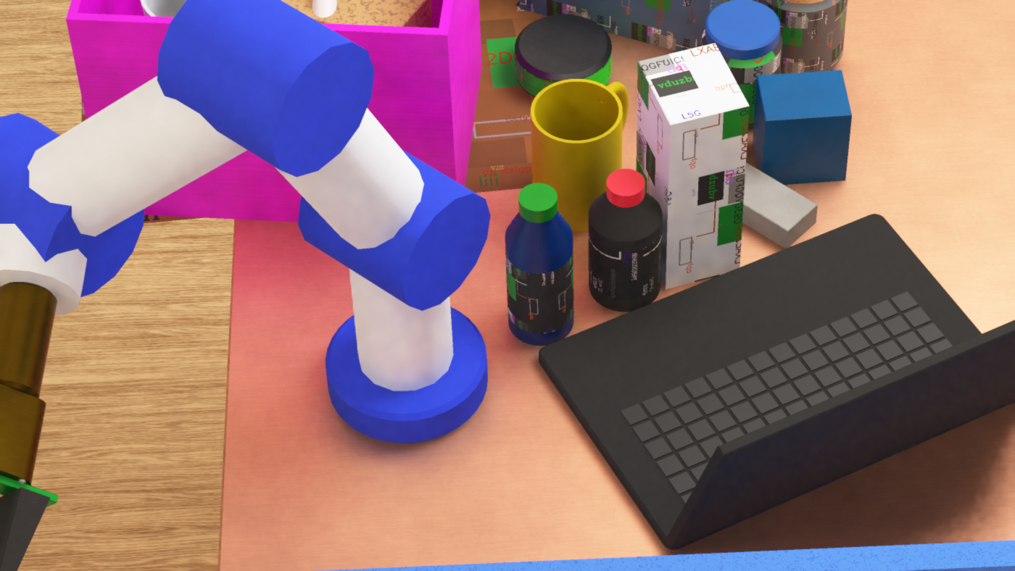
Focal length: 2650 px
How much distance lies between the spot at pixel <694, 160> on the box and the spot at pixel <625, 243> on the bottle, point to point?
0.09 m
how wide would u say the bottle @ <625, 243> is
0.06 m
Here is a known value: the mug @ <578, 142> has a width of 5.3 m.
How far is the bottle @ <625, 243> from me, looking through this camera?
2.08 m
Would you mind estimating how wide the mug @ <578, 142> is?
Roughly 0.07 m. The 5.3 m figure must have the wrong number or unit.
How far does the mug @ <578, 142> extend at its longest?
0.13 m
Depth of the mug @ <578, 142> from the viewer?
2.13 m
